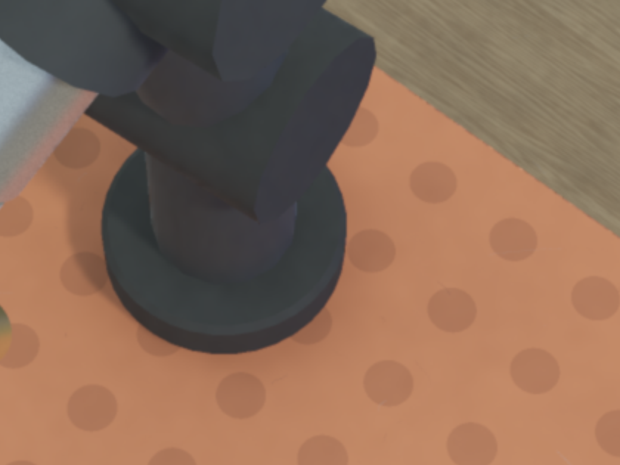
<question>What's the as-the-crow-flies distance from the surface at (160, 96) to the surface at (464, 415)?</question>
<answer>0.309 m.</answer>
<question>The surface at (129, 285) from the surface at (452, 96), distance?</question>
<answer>1.151 m.</answer>
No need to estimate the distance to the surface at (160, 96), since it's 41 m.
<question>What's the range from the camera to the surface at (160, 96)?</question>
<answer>That 41 m doesn't fit this picture. I'd estimate 0.937 m.</answer>
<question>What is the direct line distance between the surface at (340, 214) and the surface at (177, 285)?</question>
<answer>0.101 m.</answer>
